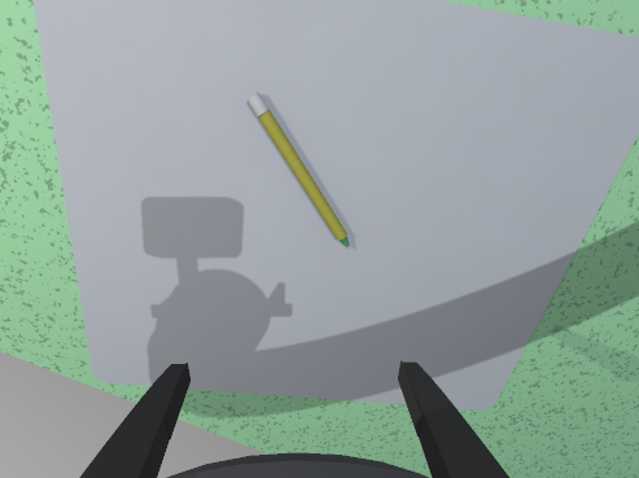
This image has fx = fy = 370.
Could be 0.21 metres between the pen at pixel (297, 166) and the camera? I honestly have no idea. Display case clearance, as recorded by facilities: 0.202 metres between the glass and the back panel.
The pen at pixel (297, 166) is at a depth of 0.276 metres.
